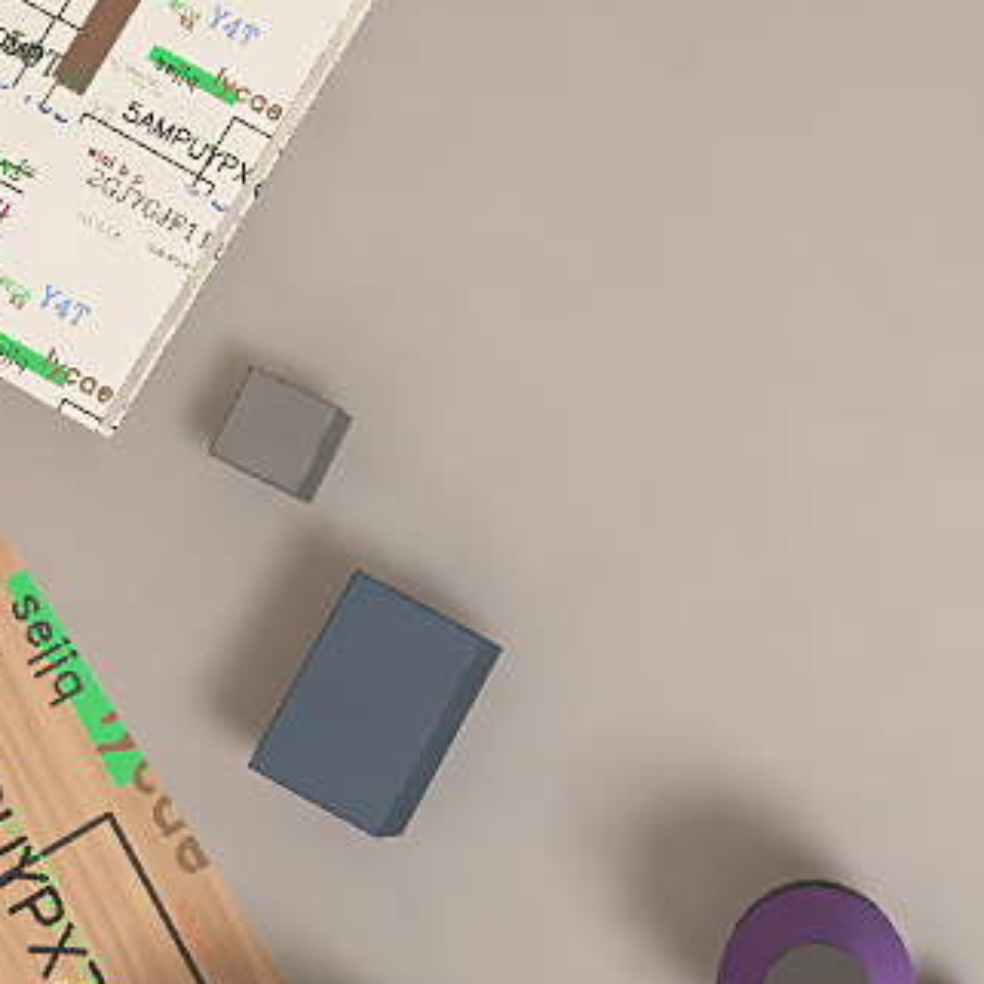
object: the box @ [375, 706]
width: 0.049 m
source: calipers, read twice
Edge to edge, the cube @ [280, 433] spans 0.036 m.
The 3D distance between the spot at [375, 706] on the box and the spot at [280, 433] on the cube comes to 0.096 m.
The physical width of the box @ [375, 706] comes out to 0.049 m.
